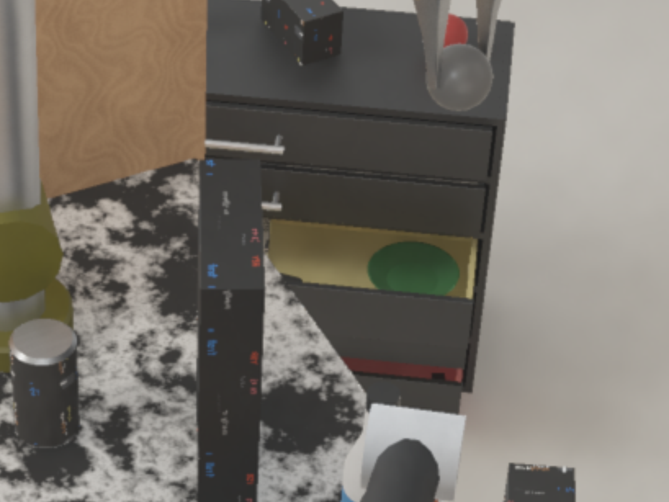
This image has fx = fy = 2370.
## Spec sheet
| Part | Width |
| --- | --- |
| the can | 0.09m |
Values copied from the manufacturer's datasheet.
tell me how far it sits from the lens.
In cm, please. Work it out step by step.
True size = 9.0 cm (given)
Edge pixels: (13, 384), (78, 382)
Size in the image = √((78 - 13)² + (384 - 382)²) = 65 px
Depth = focal length × true size / size in the image = 2370 × 9.0 / 65 = 328.2 cm
